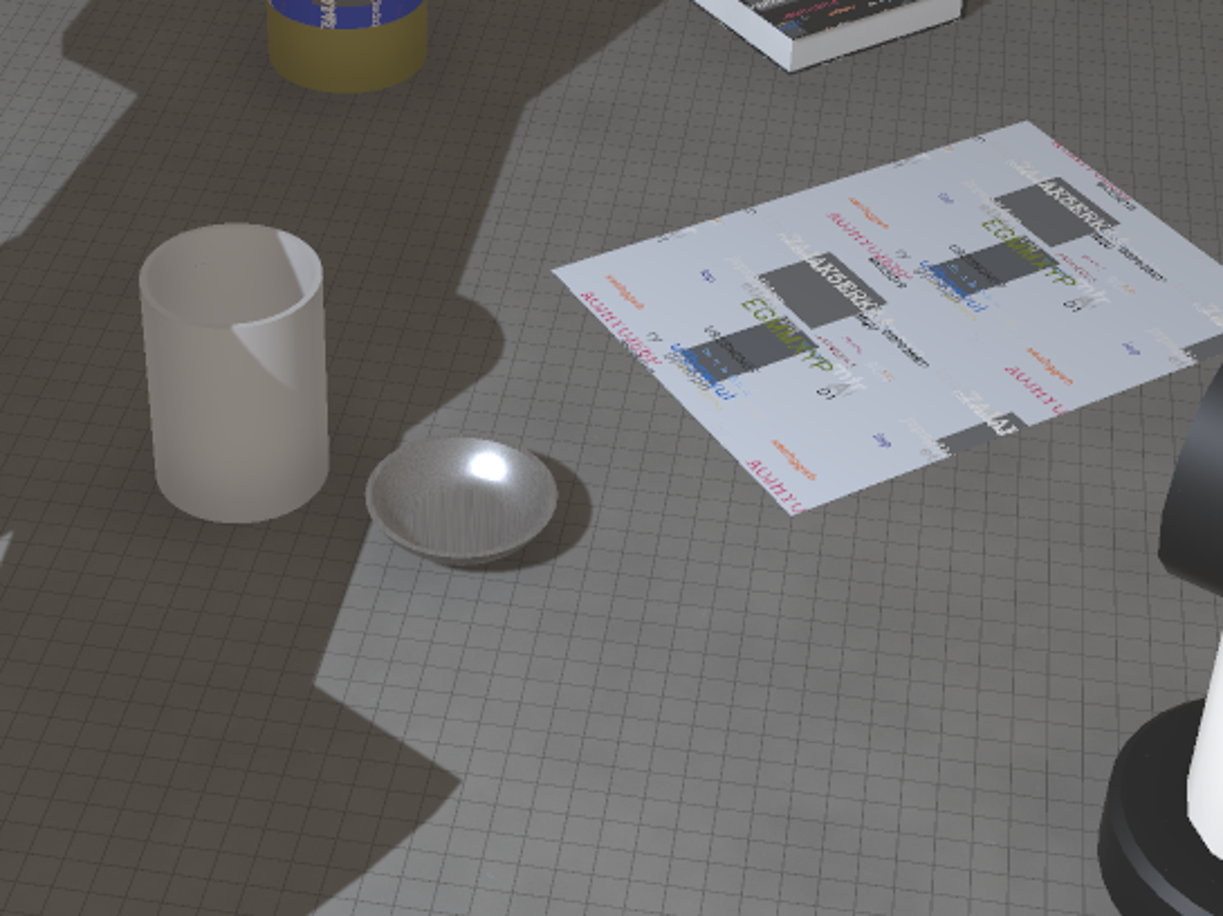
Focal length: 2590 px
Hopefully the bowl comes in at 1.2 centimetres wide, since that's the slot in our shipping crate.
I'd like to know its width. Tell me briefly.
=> The bowl has a width of 8.1 centimetres.
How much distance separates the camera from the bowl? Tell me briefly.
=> The camera sees the bowl at a depth of 112.7 centimetres.
